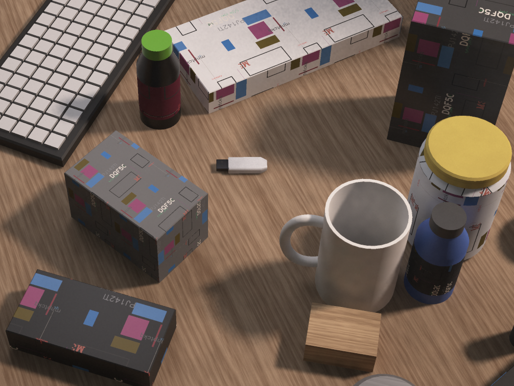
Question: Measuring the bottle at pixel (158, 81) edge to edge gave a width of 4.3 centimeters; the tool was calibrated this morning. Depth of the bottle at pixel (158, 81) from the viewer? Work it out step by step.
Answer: True size = 4.3 cm (given)
Endpoints: (137, 80), (180, 78)
Apparent size = √((180 - 137)² + (80 - 78)²) = 43 px
Focal length ≈ 1070 px
Depth = focal length · true size / apparent size = 1070 · 4.3 / 43 = 107.0 cm
